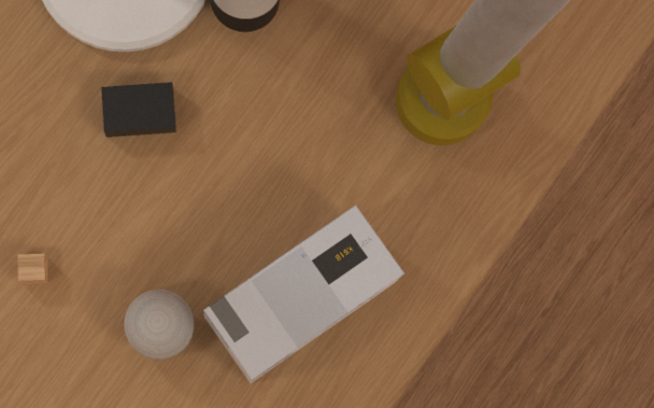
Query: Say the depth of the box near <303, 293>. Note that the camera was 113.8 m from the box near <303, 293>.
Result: About 113.8 centimetres, going by the photo. Is 113.8 m a typo?
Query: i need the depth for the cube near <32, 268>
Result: 117.8 centimetres
